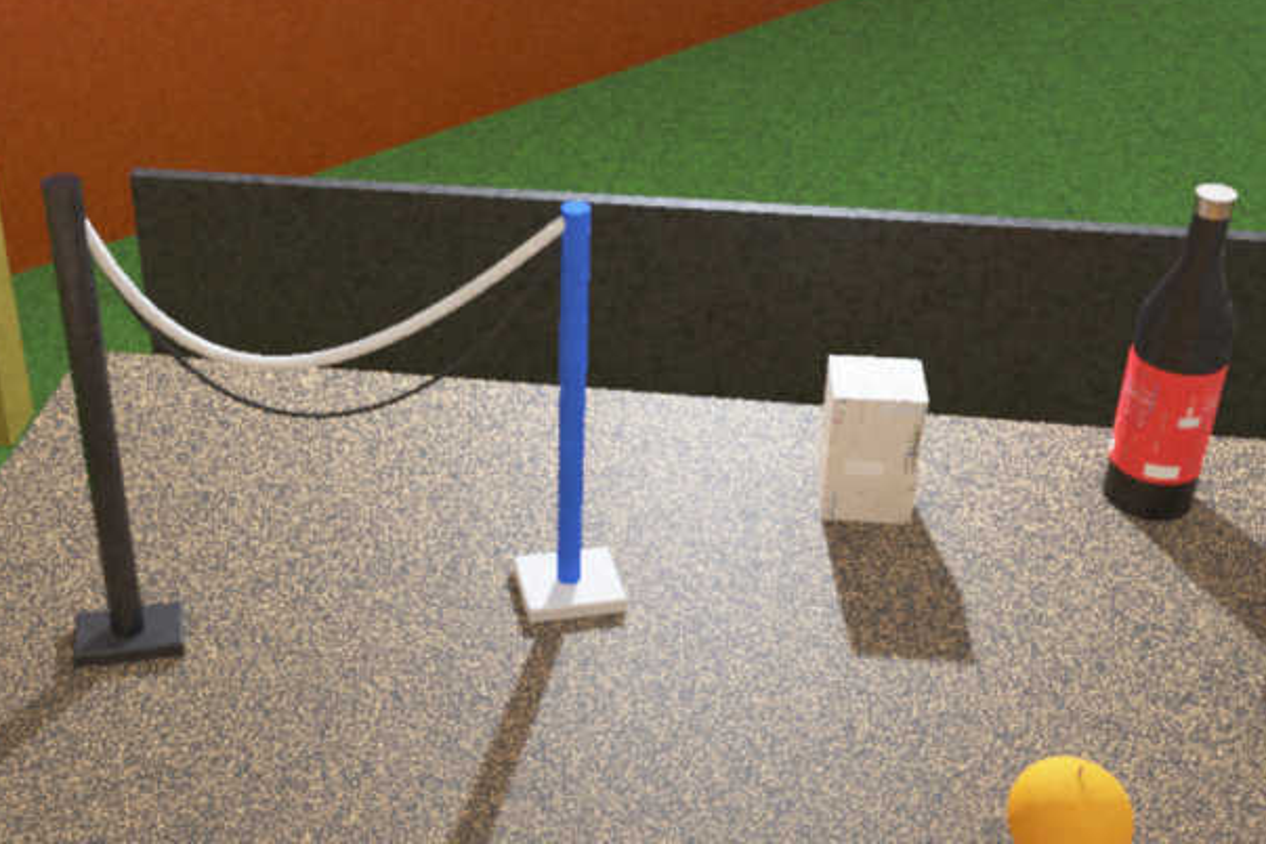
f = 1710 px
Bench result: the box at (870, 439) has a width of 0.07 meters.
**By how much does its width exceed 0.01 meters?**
0.06 meters

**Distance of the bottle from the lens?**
About 1.17 meters

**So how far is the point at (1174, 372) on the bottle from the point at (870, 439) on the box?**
About 0.21 meters

